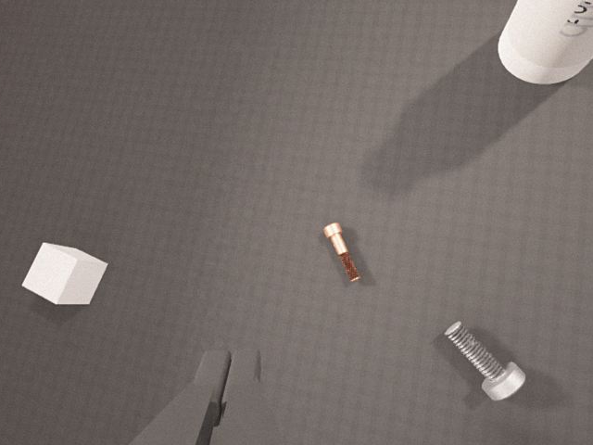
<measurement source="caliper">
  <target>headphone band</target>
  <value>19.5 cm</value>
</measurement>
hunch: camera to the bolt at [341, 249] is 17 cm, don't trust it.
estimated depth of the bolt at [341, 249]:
20.4 cm.
